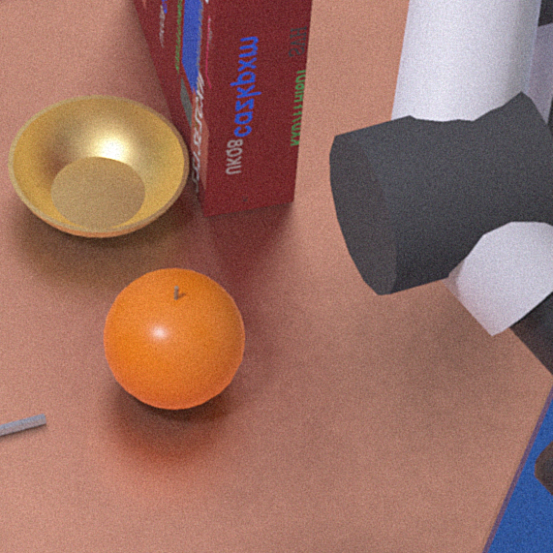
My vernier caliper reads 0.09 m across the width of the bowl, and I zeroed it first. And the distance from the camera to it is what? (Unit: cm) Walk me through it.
Physical size = 9.0 cm (given)
Edges: (8, 166), (188, 166)
Size in pixels = 188 − 8 = 180 px
Focal length ≈ 3050 px
Distance = focal length × physical size / size in pixels = 3050 × 9.0 / 180 = 152.5 cm
